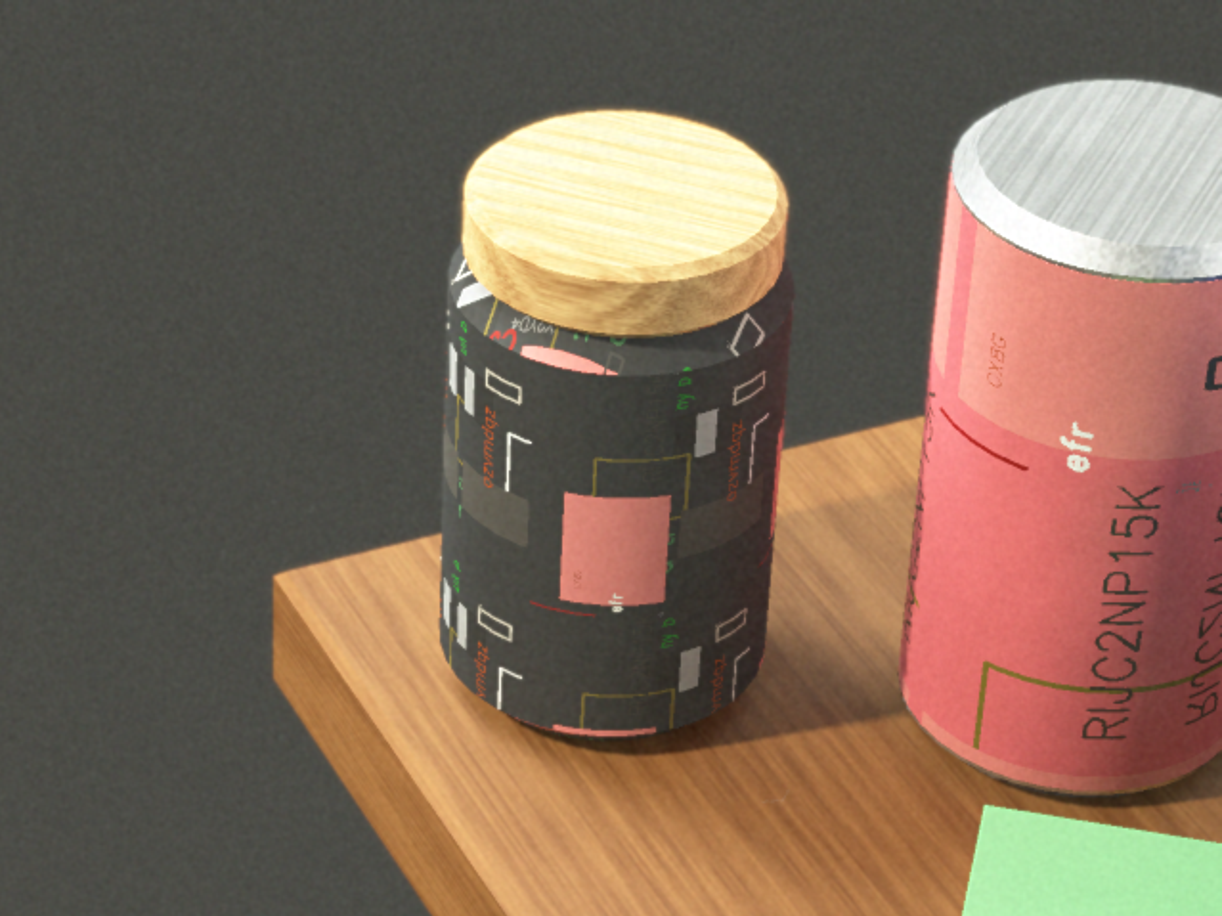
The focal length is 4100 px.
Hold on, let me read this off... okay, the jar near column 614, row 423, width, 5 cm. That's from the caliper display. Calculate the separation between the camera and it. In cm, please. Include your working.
Real size ≈ 5.0 cm (given)
Edge pixels: (444, 421), (782, 430)
Apparent size = √((782 - 444)² + (430 - 421)²) = 338 px
Distance = focal length × real size / apparent size = 4100 × 5.0 / 338 = 60.7 cm
